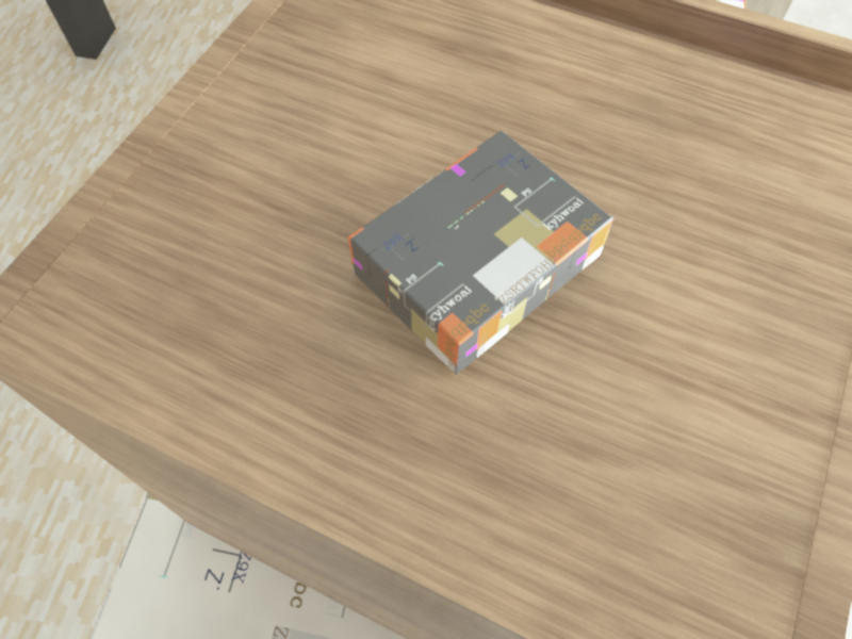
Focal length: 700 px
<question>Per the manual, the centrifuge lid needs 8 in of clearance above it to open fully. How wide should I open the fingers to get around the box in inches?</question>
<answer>roughly 3.7 in</answer>
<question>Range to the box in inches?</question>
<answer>roughly 11.5 in</answer>
